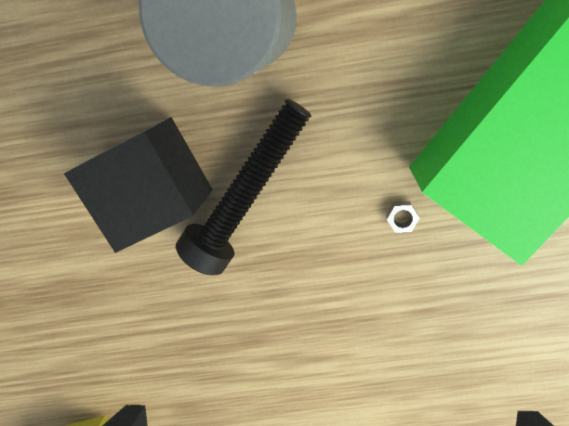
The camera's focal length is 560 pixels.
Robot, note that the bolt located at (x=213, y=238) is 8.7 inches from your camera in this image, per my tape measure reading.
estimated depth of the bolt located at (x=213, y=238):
8.7 inches
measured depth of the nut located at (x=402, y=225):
8.9 inches
